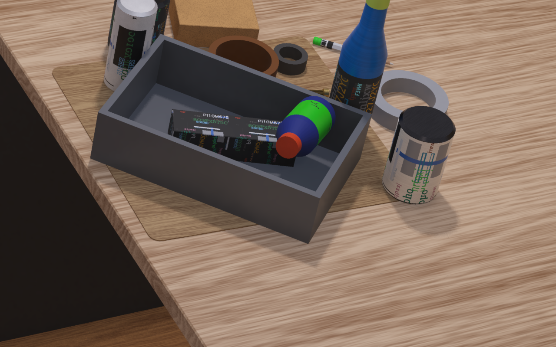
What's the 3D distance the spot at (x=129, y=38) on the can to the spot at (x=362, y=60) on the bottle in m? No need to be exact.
roughly 0.3m
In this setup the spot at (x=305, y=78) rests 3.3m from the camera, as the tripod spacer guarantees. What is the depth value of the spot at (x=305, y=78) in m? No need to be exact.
3.3m
